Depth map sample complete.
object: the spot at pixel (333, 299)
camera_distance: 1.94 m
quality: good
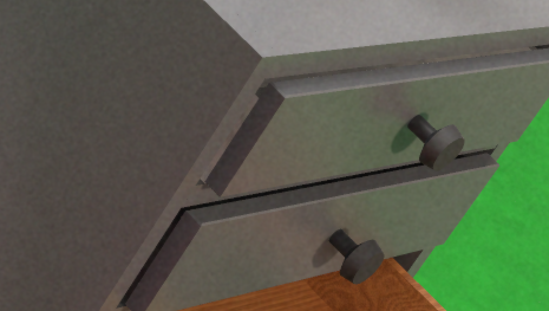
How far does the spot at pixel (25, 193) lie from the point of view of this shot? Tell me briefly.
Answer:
The distance from the camera to the spot at pixel (25, 193) is 1.58 m.
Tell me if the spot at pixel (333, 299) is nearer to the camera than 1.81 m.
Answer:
no
